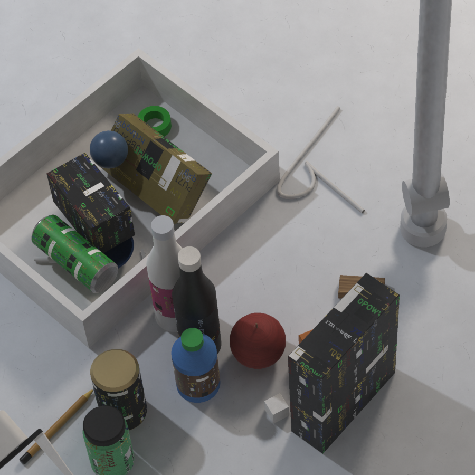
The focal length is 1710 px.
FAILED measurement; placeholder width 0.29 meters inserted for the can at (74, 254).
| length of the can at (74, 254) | 0.14 meters. |
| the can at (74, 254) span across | 0.05 meters. |
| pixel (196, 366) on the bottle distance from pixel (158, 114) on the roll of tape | 0.51 meters. |
